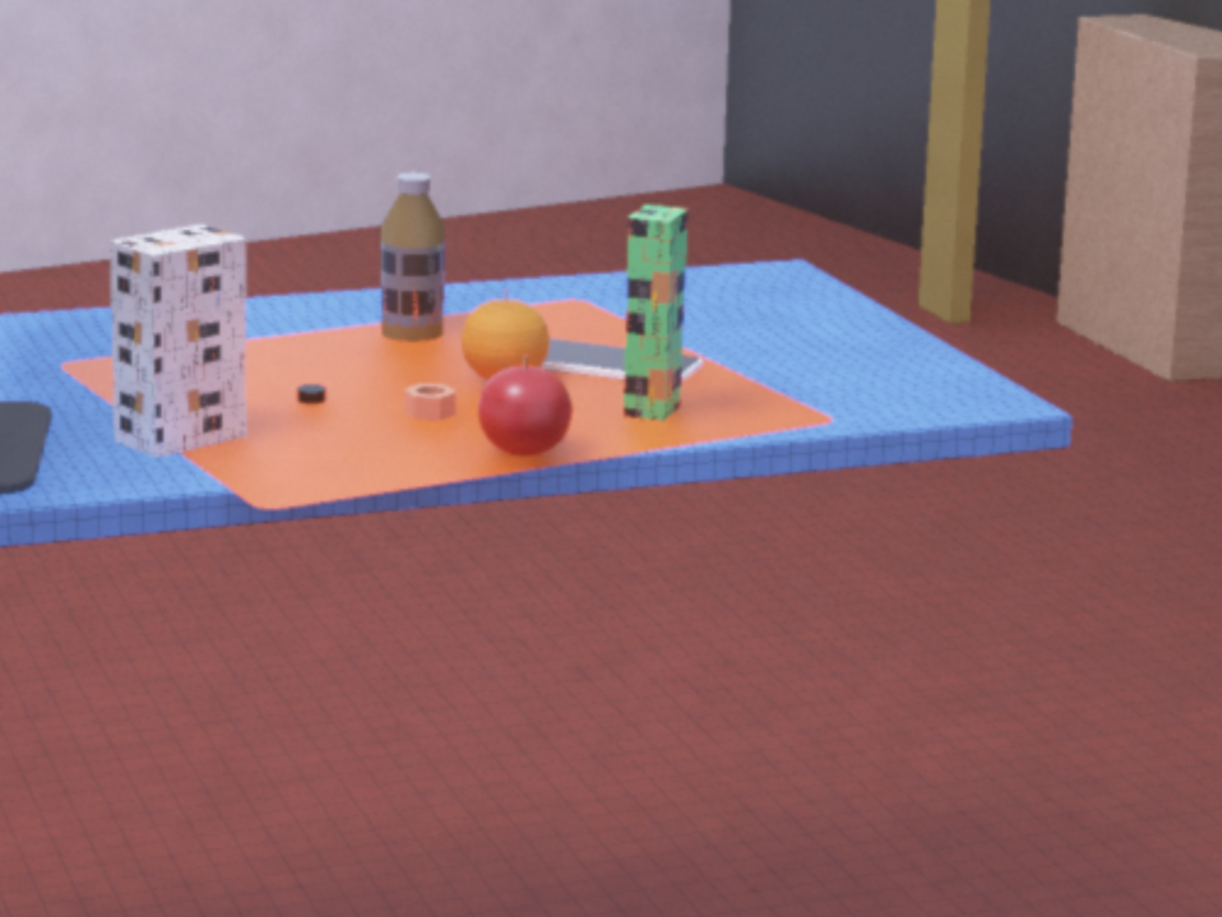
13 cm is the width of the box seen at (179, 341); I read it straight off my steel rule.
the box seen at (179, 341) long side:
22 cm
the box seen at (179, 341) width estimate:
13 cm
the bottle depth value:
337 cm
